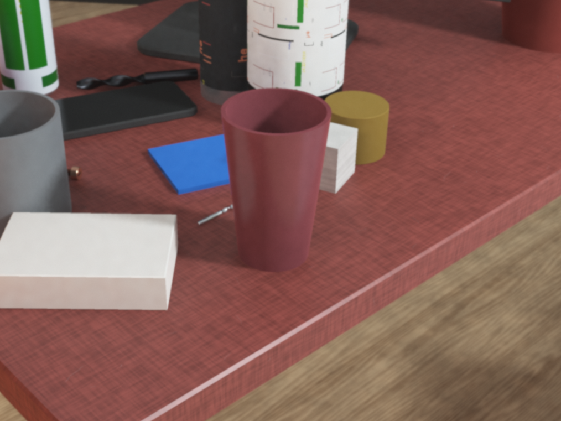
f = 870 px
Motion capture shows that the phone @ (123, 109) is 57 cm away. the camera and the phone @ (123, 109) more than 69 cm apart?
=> Nope.
